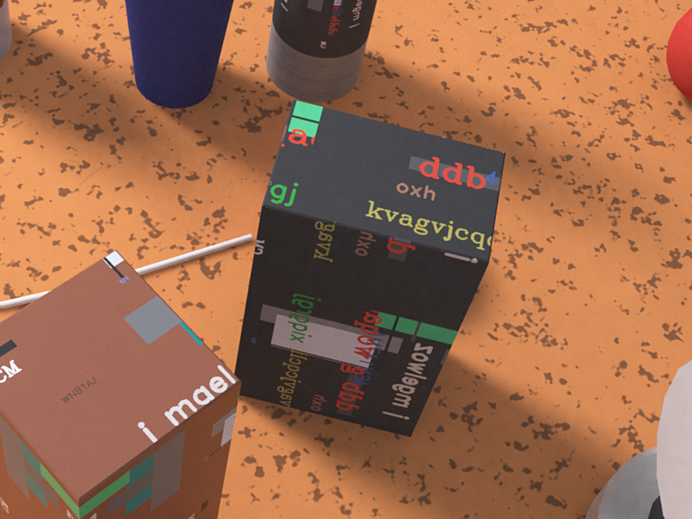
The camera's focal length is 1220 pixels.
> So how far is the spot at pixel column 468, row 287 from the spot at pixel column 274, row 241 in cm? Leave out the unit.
8.5
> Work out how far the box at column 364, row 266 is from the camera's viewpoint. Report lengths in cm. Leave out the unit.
52.5
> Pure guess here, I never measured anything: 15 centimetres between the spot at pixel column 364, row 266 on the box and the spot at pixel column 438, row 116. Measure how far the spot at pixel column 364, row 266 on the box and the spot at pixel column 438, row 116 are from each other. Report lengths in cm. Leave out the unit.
26.8
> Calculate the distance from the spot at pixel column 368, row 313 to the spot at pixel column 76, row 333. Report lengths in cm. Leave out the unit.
16.4
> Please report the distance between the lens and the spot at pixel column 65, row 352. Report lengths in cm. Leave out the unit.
42.3
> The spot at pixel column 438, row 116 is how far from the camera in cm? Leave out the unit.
77.2
